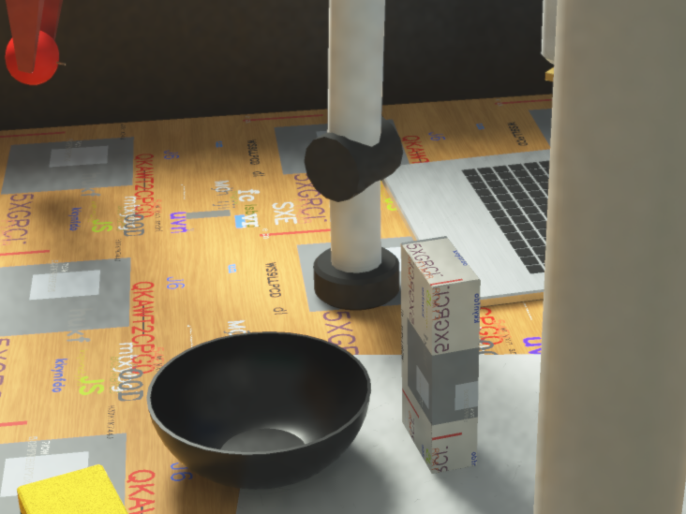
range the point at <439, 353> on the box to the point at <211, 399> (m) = 0.231
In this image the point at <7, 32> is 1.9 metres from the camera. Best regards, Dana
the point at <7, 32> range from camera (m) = 1.9
